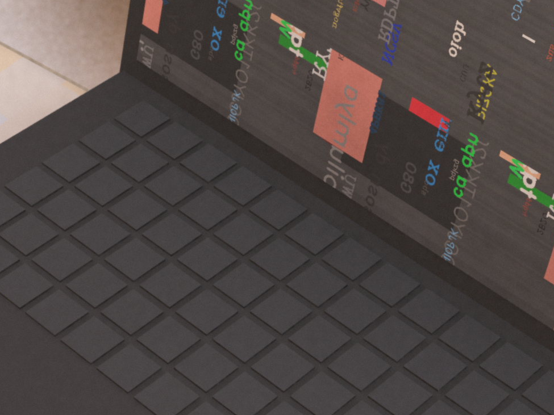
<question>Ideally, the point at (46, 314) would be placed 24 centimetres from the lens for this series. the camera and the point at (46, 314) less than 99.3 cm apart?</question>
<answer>Yep</answer>
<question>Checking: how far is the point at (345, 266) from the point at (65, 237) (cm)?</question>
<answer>10.6 cm</answer>
